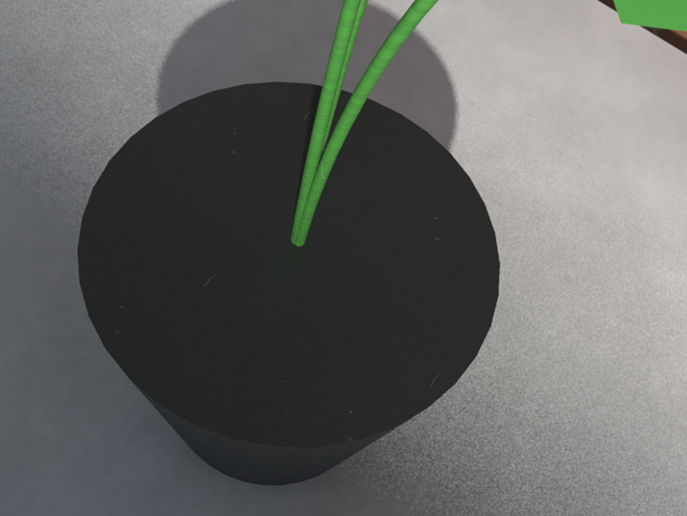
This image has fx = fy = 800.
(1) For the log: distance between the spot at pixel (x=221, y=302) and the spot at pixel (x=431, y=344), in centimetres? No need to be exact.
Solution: 7 cm
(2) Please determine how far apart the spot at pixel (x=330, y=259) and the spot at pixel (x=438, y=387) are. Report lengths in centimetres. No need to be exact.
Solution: 6 cm
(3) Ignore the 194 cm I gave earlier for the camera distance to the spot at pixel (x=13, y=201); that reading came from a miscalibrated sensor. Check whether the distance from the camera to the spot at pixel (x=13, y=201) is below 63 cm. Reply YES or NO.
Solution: YES
